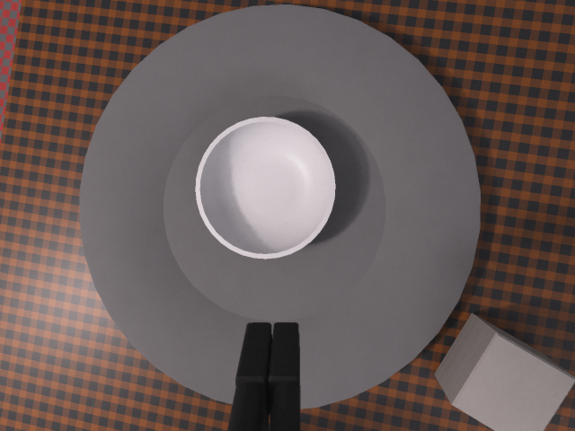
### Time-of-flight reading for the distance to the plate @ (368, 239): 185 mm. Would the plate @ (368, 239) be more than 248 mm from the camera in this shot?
No

